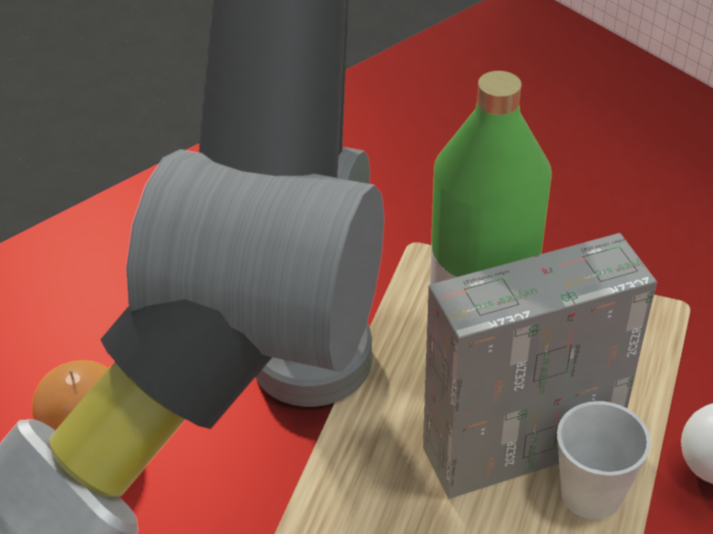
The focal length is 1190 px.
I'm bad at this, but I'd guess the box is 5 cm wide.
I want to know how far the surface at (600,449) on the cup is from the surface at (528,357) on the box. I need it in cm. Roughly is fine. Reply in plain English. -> A string stretched from the surface at (600,449) on the cup to the surface at (528,357) on the box would measure 14 cm.
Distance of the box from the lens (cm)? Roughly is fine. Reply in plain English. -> The camera sees the box at a depth of 87 cm.
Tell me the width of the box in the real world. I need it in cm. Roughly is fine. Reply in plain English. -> The physical width of the box comes out to 17 cm.
